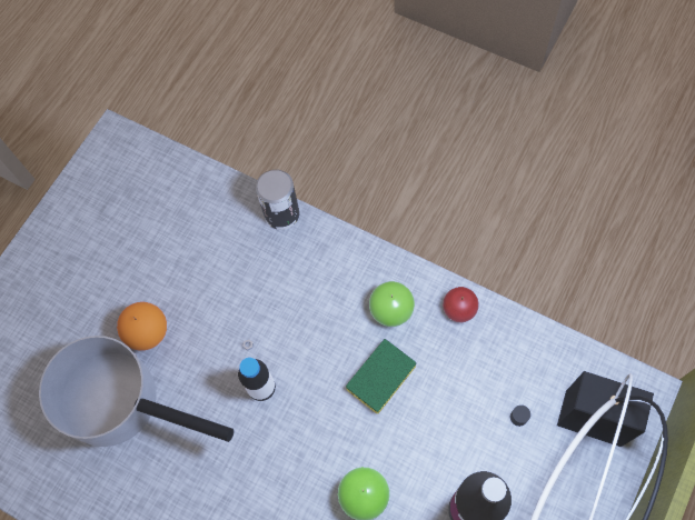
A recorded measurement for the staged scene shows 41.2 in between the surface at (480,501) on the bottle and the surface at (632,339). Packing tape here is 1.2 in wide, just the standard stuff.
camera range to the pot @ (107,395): 49.3 in
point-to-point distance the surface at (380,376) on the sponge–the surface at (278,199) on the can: 11.8 in
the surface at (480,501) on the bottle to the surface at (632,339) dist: 41.2 in
